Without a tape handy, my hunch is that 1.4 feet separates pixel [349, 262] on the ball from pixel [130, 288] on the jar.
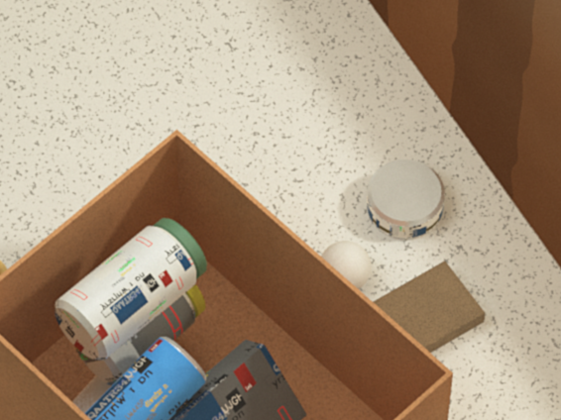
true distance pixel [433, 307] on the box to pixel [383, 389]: 0.5 feet
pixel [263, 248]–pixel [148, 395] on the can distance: 0.7 feet
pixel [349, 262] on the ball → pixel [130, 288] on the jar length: 1 foot
